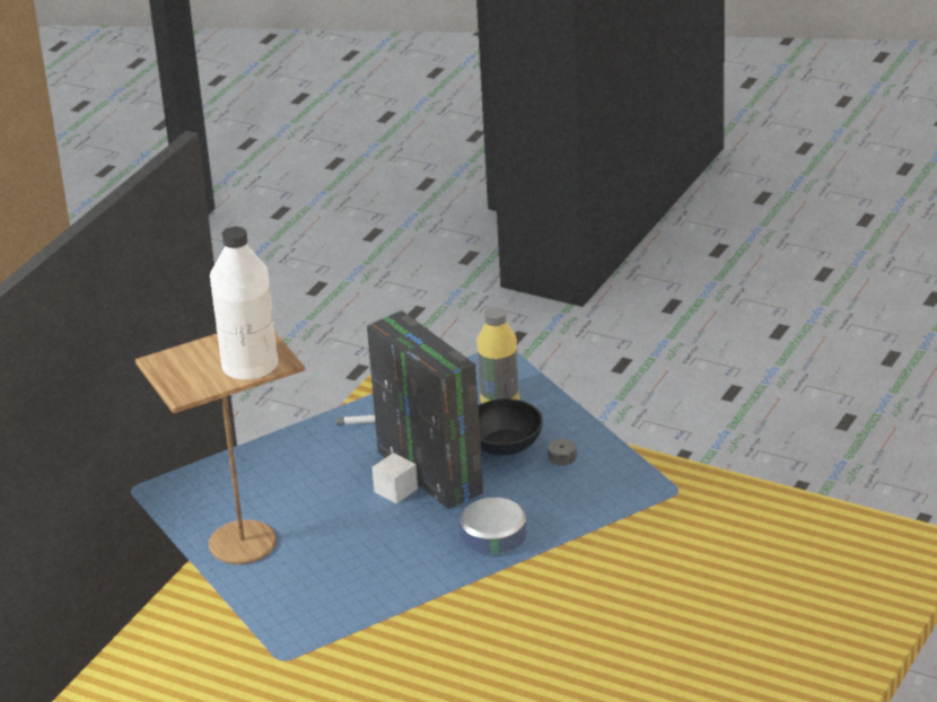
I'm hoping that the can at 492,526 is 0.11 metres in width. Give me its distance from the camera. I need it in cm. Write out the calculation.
Physical span ≈ 8.2 cm
Opposite edges: (461, 526), (525, 526)
Apparent span = 525 - 461 = 64 px
Focal length ≈ 2600 px
Distance from the camera = focal length × physical span / apparent span = 2600 × 8.2 / 64 = 333.1 cm
